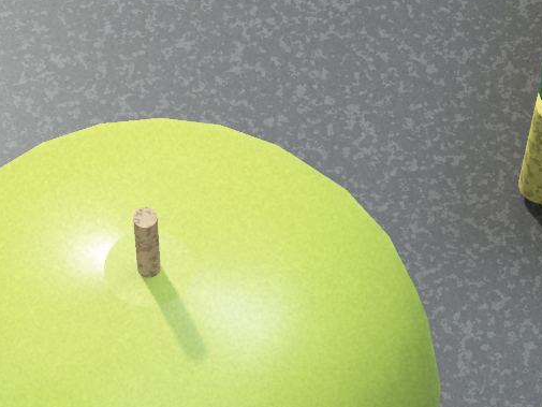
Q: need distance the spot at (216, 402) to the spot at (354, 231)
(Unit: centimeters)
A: It's about 3 cm.
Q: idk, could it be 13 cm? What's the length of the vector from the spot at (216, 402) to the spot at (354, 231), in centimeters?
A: That's roughly 3 cm.
